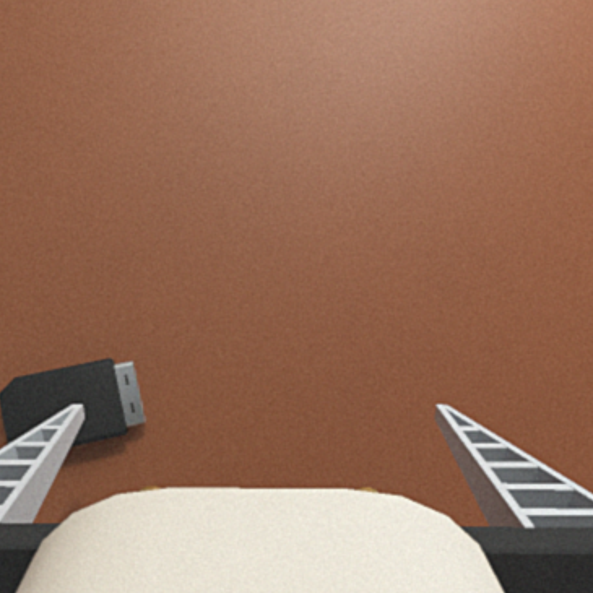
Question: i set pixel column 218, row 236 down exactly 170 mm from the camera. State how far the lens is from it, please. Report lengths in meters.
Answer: 0.17 m

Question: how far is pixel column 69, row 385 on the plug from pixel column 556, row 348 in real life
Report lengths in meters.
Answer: 0.168 m

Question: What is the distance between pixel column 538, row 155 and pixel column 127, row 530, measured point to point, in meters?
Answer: 0.197 m

